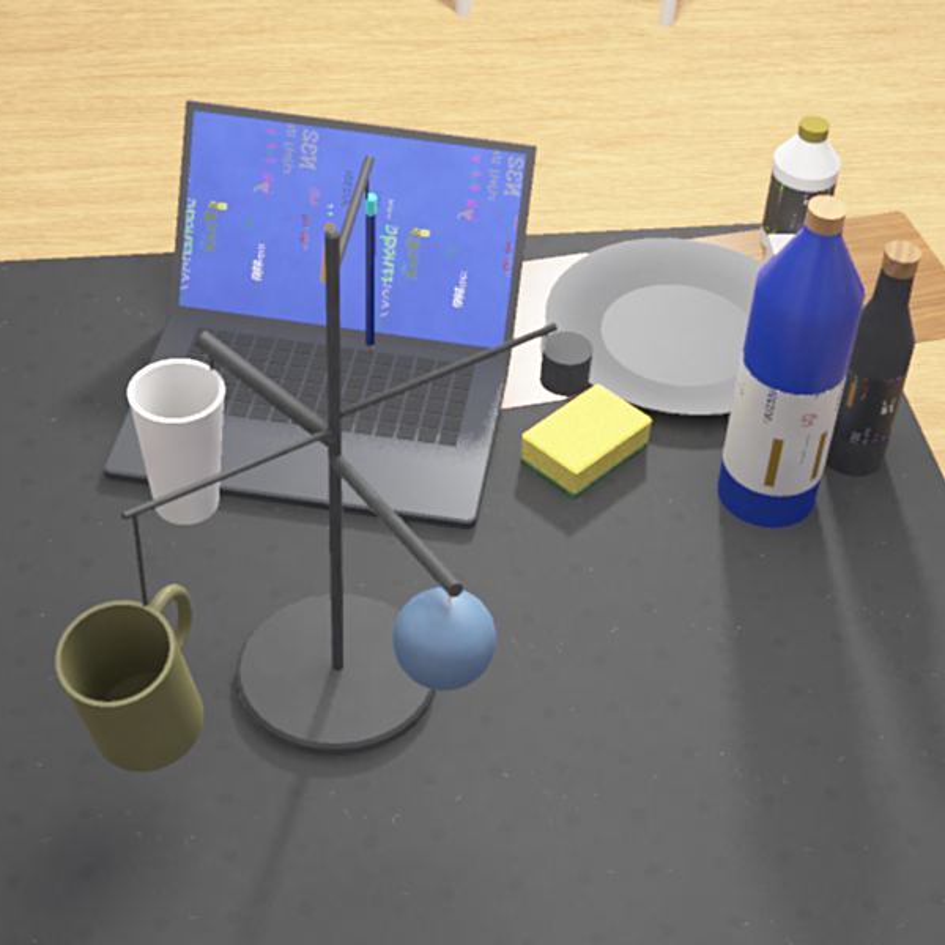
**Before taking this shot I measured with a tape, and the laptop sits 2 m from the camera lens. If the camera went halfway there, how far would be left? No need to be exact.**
1 m

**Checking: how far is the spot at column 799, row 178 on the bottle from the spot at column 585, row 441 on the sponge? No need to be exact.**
approx. 0.5 m

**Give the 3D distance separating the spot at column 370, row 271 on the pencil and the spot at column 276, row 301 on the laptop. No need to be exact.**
approx. 0.5 m

